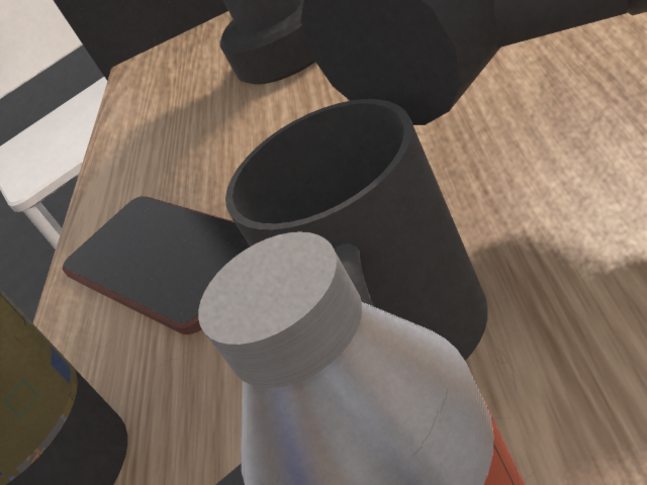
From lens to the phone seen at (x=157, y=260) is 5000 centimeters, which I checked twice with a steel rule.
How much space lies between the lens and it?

5000 centimeters can't be right. It looks like about 45 centimeters.

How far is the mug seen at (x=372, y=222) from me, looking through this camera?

26.1 centimeters.

